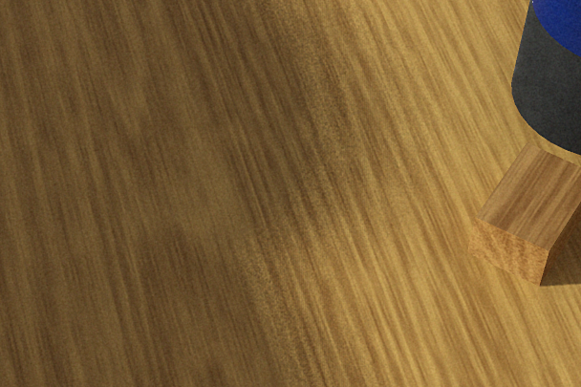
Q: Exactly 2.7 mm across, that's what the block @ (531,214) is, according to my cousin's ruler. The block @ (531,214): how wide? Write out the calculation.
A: 2.7 mm can't be right, so I'll go by the picture.
Distance ≈ 53.2 cm
Opposite edges: (494, 189), (569, 237)
Size in the image = √((569 − 494)² + (237 − 189)²) = 89 px
Focal length ≈ 1730 px
Real size = distance × size in the image ÷ focal length = 53.2 × 89 ÷ 1730 = 2.7 cm
